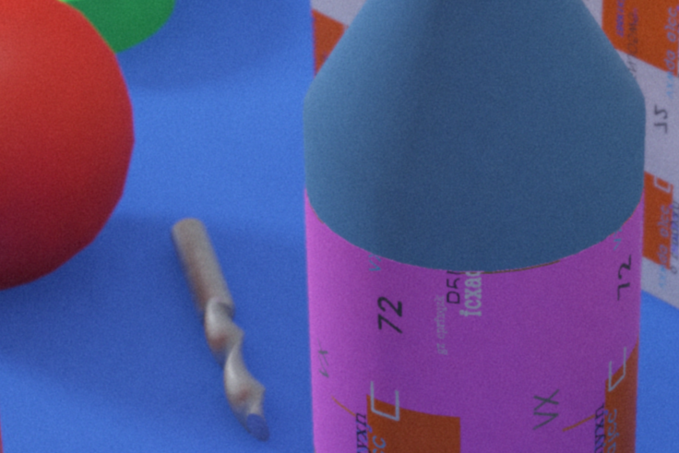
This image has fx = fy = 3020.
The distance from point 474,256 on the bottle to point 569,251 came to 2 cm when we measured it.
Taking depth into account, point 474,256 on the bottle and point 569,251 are 2 cm apart.
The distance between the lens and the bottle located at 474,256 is 60 cm.
